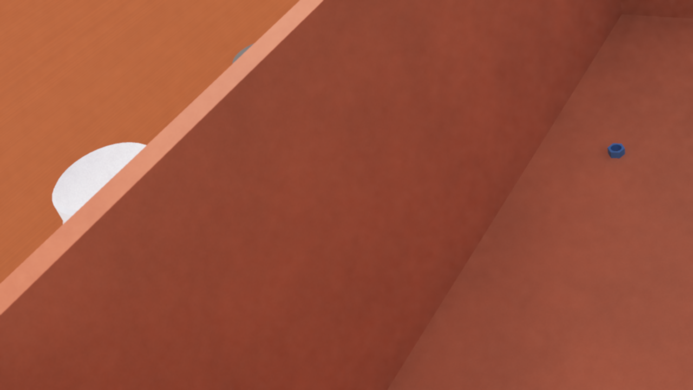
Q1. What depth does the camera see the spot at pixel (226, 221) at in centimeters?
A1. 33.8 cm

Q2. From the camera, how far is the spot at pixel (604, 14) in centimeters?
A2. 67 cm

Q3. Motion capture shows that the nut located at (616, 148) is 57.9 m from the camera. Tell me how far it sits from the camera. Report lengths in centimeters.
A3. Roughly 57.9 cm. The 57.9 m figure must have the wrong number or unit.

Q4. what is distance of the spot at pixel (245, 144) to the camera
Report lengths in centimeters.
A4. 34 cm

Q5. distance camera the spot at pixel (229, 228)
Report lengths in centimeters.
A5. 34 cm

